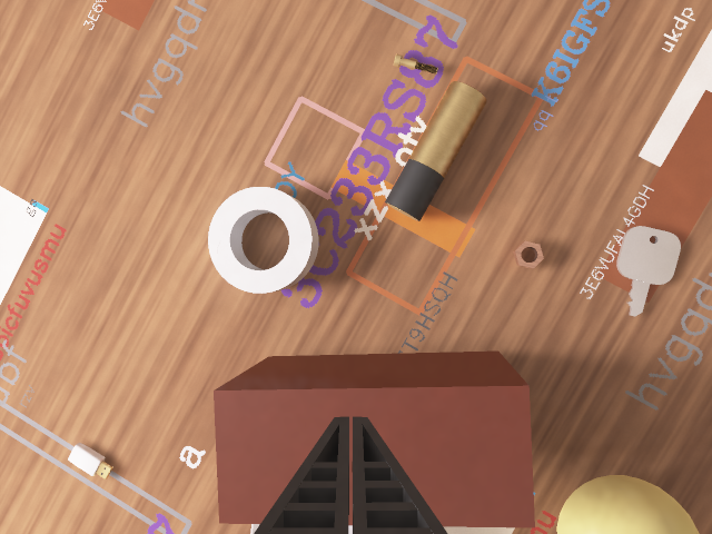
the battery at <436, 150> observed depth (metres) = 0.271
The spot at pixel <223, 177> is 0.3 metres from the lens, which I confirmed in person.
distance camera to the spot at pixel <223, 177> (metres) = 0.3
